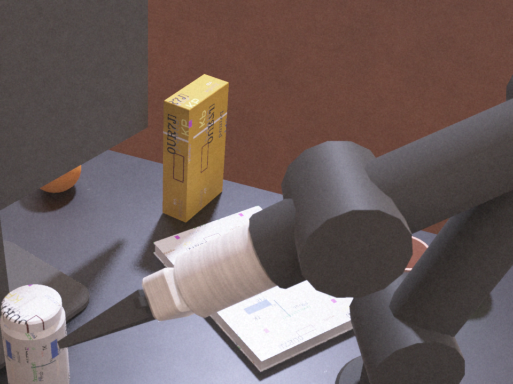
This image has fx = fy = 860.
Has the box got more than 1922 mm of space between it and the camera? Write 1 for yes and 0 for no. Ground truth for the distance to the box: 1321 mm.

0

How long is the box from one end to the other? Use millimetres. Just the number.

227

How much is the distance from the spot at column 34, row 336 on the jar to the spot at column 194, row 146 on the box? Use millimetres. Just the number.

435

